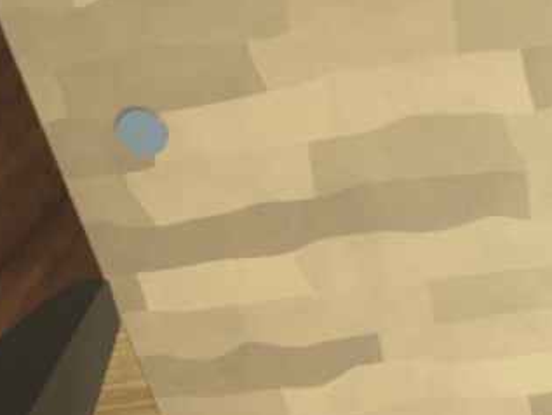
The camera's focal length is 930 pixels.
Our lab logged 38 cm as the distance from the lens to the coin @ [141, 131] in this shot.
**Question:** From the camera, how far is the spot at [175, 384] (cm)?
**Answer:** ~44.1 cm

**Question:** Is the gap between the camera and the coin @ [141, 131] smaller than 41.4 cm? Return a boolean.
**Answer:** true

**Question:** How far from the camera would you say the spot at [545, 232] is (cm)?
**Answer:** ~36.9 cm

